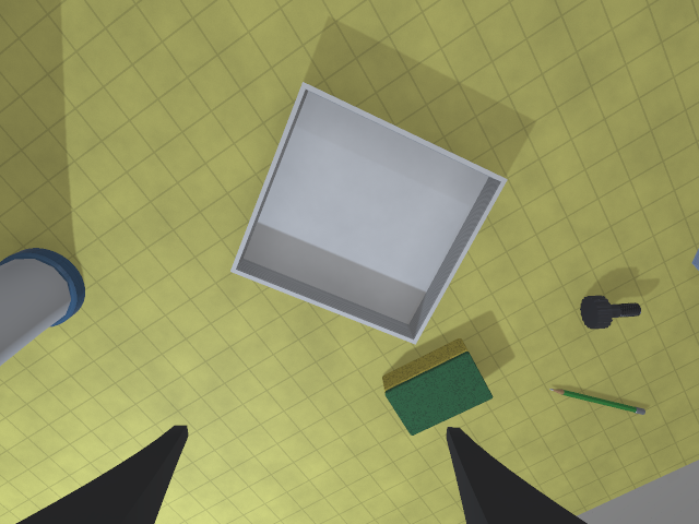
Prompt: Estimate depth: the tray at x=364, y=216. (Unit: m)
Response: 0.473

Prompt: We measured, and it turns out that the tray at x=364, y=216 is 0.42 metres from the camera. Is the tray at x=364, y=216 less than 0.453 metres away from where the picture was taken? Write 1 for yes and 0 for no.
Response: 1

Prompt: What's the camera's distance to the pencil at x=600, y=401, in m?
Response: 0.492

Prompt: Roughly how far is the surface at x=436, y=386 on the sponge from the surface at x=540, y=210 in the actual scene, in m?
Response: 0.207

